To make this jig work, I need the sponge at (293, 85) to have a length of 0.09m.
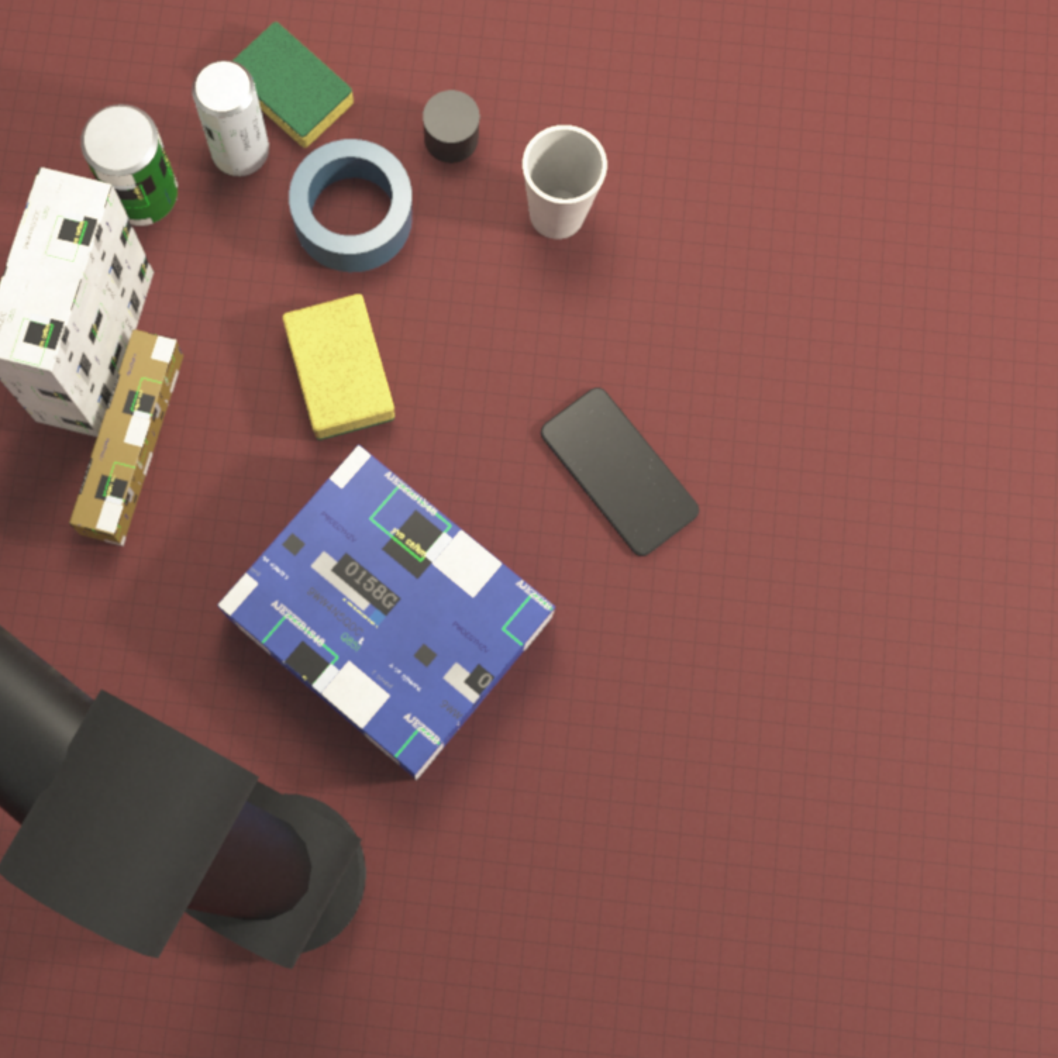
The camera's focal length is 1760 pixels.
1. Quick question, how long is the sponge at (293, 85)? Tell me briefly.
Around 0.11m, longest side.
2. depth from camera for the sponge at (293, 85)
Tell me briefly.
Looks like 1.61m.
